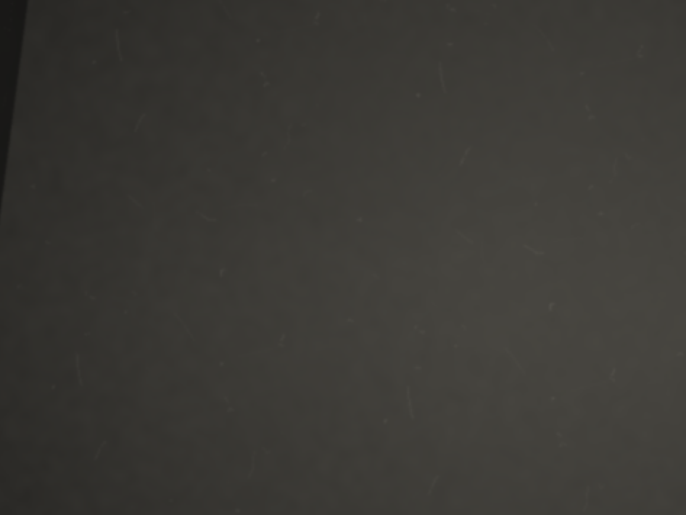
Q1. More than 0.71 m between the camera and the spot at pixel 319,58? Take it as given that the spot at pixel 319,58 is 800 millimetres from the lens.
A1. Yes

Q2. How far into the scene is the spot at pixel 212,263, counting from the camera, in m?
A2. 0.791 m

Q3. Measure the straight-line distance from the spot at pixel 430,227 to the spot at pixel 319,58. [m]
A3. 0.07 m

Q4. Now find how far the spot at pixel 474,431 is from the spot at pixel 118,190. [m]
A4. 0.146 m

